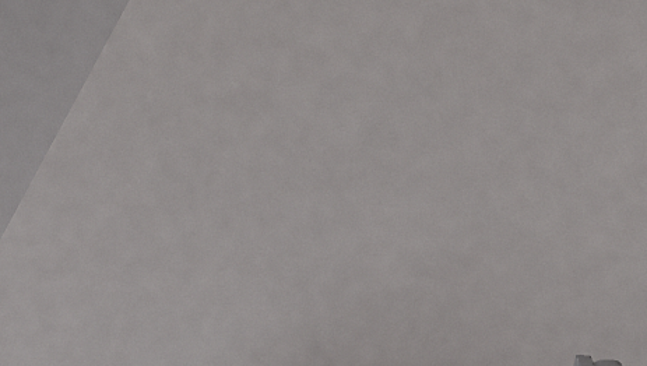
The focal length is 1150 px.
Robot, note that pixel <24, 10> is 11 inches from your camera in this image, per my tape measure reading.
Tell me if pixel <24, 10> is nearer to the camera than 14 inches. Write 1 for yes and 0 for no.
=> 1
